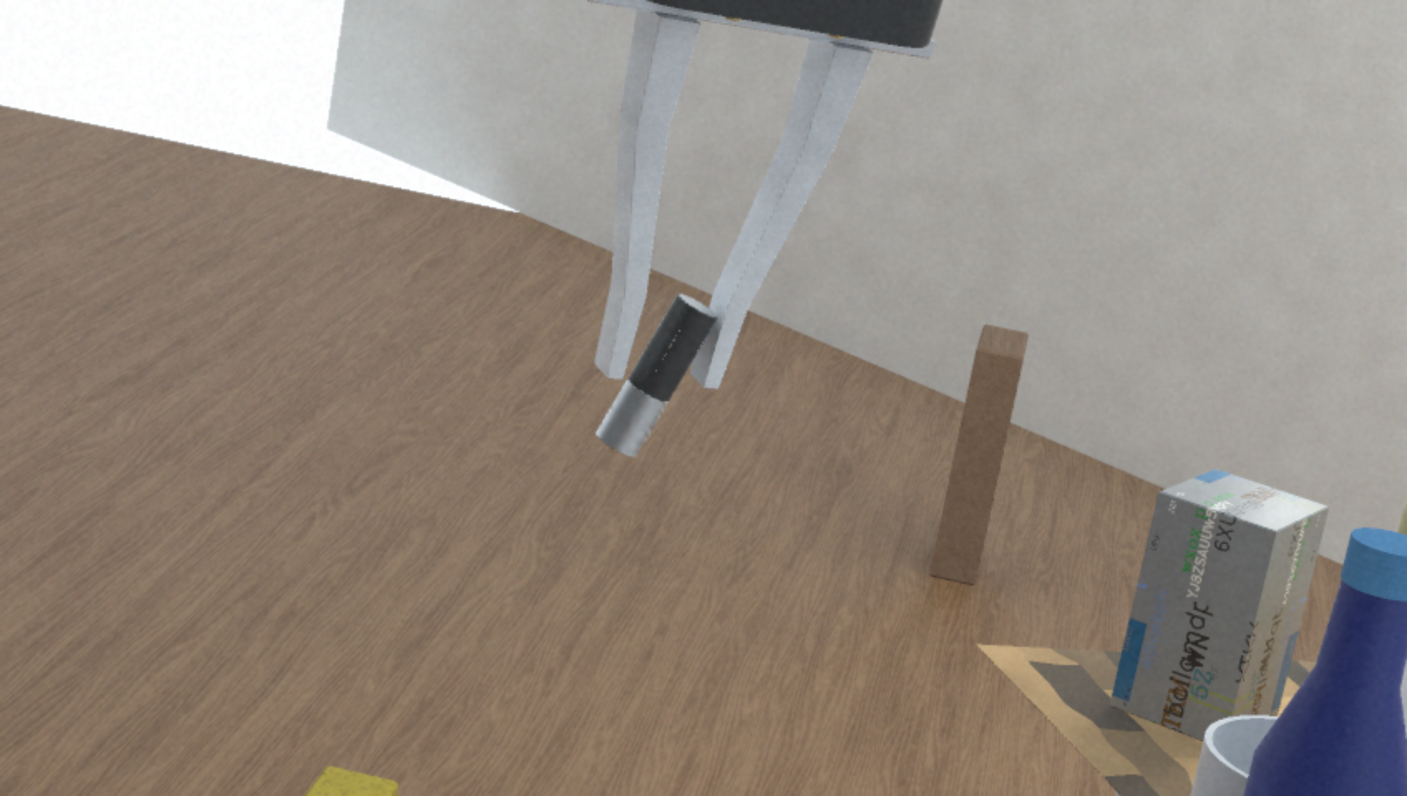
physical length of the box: 14 centimetres.
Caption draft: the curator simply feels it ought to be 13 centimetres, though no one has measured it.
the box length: 14 centimetres.
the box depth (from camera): 144 centimetres.
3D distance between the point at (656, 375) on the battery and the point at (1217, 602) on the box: 66 centimetres.
